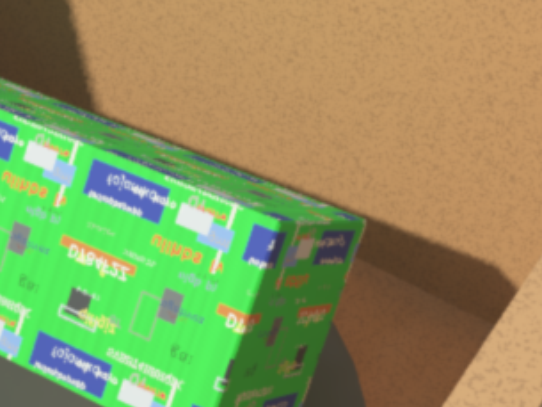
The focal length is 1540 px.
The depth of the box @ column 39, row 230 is 43.6 cm.
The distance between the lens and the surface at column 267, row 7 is 53.4 cm.
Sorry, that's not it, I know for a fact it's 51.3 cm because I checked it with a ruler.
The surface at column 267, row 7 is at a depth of 51.3 cm.
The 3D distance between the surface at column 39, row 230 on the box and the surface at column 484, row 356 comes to 18.5 cm.
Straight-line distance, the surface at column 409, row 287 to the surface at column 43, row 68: 16.2 cm.
